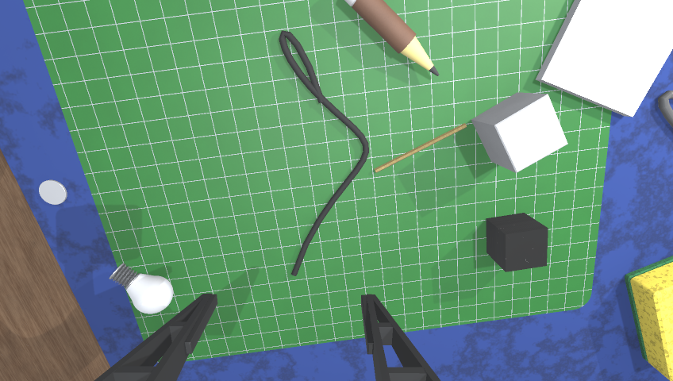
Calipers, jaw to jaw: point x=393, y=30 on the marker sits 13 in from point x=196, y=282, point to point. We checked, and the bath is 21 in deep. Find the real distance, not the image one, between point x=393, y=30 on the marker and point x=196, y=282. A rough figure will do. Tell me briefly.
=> As the crow flies, point x=393, y=30 on the marker to point x=196, y=282 is 13 in.
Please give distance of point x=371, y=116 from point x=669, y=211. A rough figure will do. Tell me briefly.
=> Measured in 3D, the distance from point x=371, y=116 to point x=669, y=211 is 14 in.
